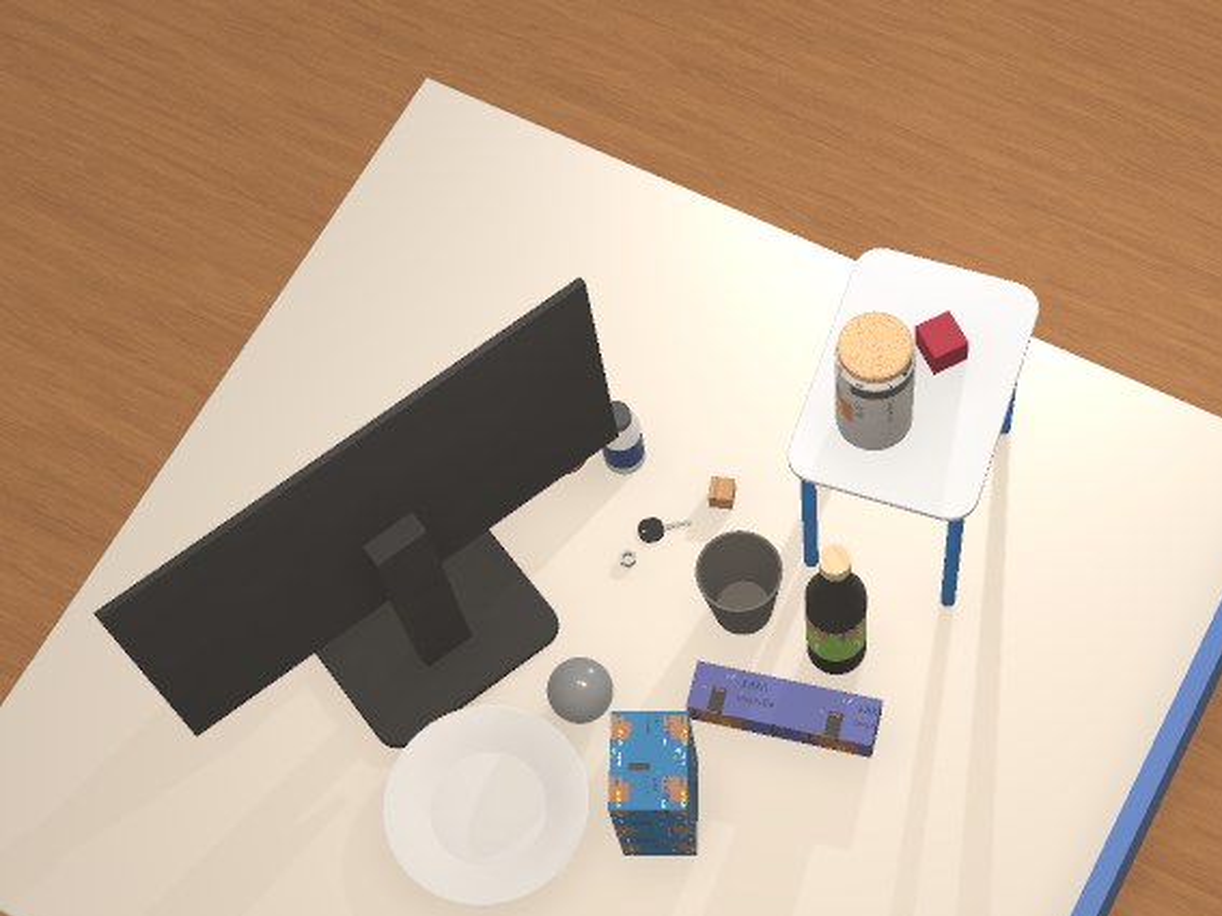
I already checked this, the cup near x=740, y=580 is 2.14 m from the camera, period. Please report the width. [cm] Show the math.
Depth ≈ 214.0 cm (given)
Endpoints: (697, 583), (779, 583)
Size in pixels = 779 − 697 = 82 px
Focal length ≈ 2270 px
True size = depth × size in pixels / focal length = 214.0 × 82 / 2270 = 7.7 cm
